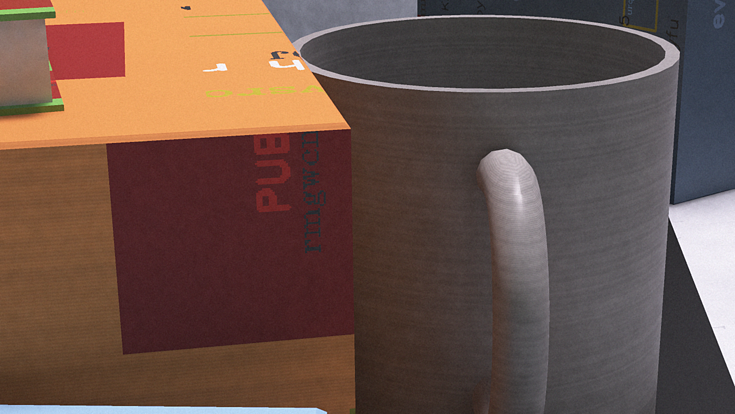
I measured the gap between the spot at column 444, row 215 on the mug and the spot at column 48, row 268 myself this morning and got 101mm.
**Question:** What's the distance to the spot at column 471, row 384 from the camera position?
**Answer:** About 282mm.

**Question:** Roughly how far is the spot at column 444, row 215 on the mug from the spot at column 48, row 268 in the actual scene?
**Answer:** 101mm.

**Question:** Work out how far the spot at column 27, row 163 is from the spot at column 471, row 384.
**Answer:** About 128mm.

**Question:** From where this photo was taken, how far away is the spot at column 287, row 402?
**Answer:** About 210mm.

